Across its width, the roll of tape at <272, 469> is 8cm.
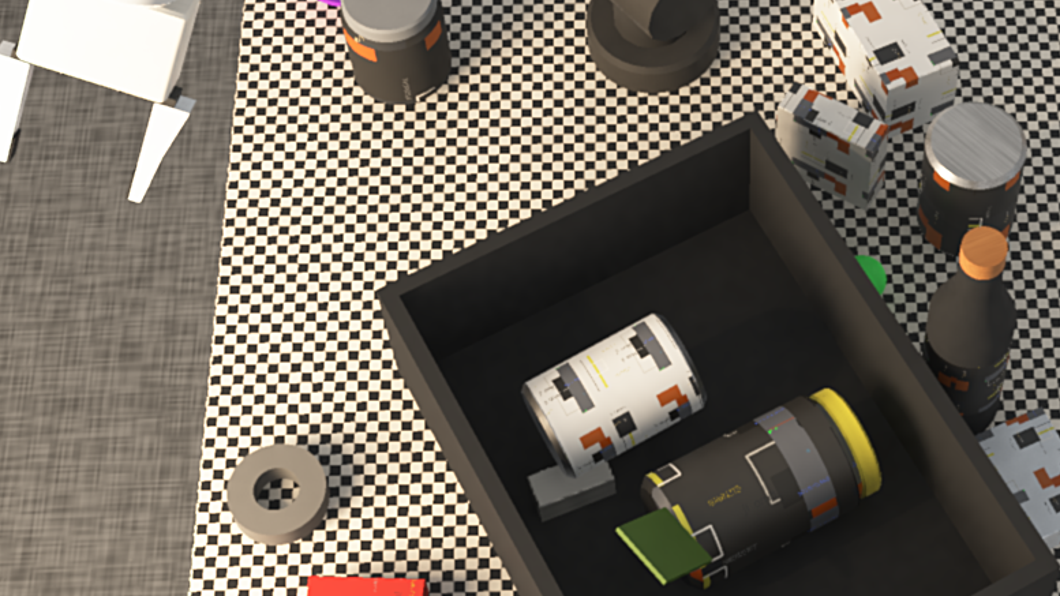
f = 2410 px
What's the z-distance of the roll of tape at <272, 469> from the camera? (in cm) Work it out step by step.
Real size ≈ 8.0 cm (your figure)
Opposite edges: (229, 510), (325, 478)
Apparent size = √((325 − 229)² + (510 − 478)²) = 101 px
Distance = focal length × real size ÷ apparent size = 2410 × 8.0 ÷ 101 = 190.9 cm
